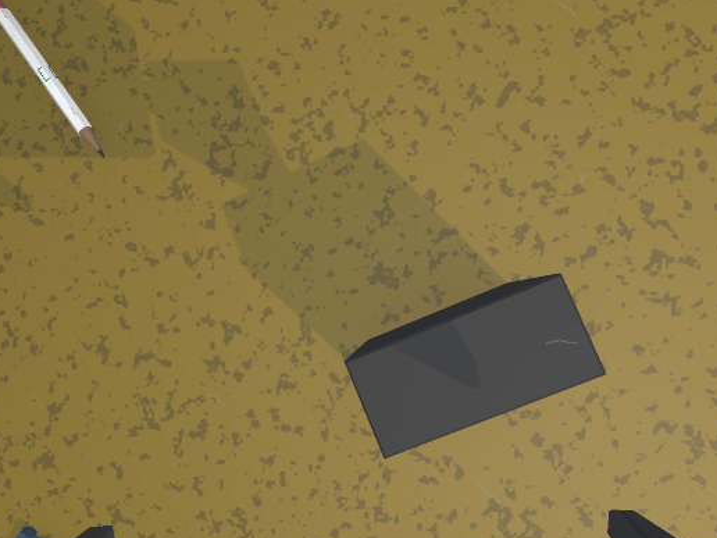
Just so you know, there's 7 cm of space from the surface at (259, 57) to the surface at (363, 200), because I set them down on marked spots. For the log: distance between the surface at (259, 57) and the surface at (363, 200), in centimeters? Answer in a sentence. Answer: I get 7 cm.
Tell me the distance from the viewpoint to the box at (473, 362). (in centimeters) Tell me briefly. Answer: 13 cm from the camera.
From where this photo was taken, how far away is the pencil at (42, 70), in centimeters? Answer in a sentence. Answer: That's 22 cm.
